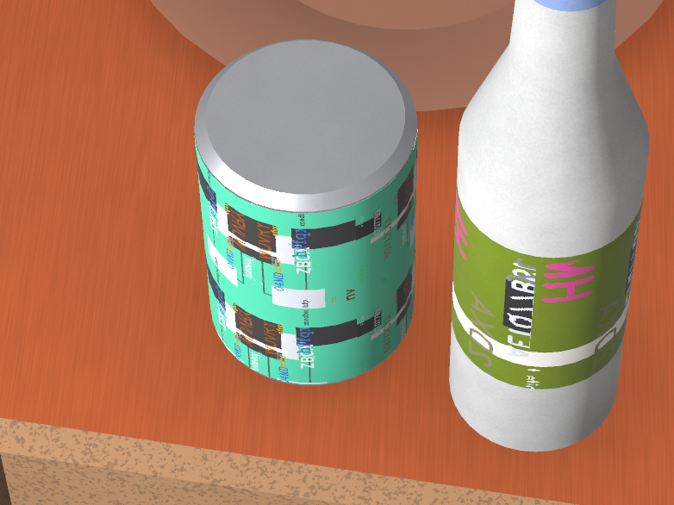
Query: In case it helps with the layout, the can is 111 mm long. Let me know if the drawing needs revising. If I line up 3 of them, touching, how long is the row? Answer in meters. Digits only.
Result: 0.333
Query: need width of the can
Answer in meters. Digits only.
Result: 0.064
